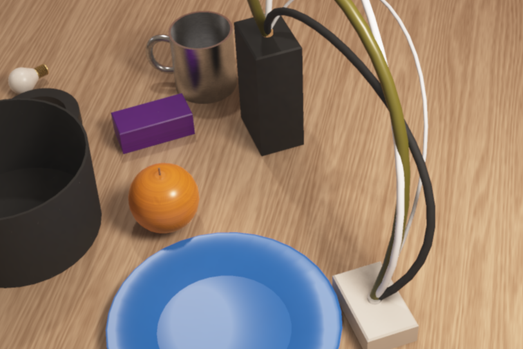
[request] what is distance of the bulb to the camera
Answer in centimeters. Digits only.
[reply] 134
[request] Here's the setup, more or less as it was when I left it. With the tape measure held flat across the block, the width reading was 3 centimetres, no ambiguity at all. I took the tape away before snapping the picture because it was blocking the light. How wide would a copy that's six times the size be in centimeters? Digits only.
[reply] 18
